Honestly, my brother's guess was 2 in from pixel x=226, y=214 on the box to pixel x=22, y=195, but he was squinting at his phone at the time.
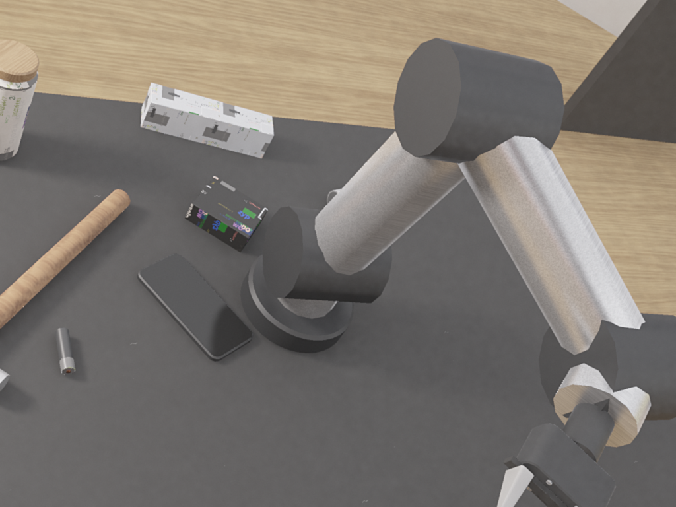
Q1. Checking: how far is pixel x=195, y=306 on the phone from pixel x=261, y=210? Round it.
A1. 7 in

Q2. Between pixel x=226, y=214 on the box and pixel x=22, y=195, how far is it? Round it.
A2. 10 in

